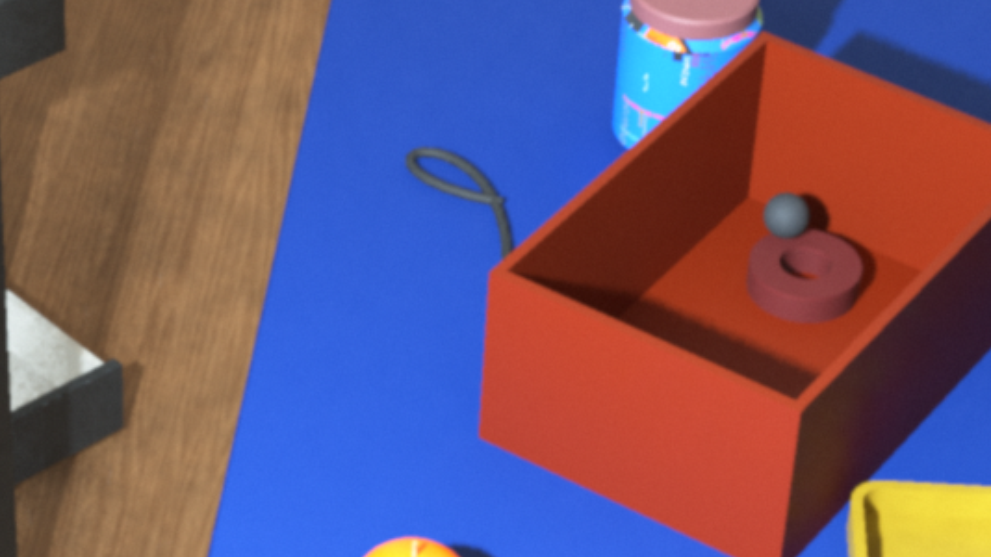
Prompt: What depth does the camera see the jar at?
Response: 7.5 feet

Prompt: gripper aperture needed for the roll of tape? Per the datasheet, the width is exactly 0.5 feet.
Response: 0.5 feet

